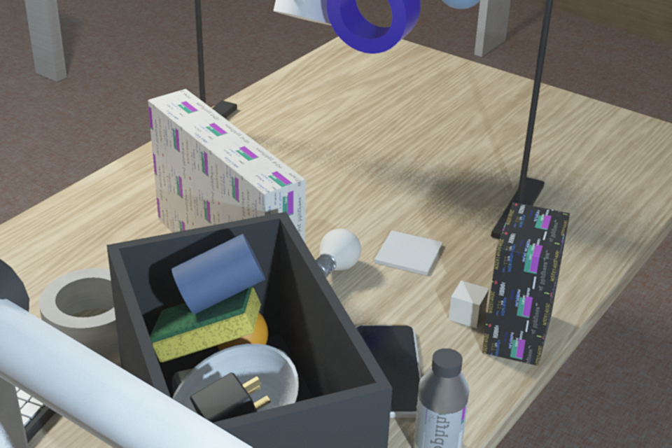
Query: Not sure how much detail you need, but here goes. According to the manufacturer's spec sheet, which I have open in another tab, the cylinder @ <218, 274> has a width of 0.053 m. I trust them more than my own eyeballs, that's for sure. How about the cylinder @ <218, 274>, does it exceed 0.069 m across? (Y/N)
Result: N.
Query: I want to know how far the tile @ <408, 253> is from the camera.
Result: 1.394 m.
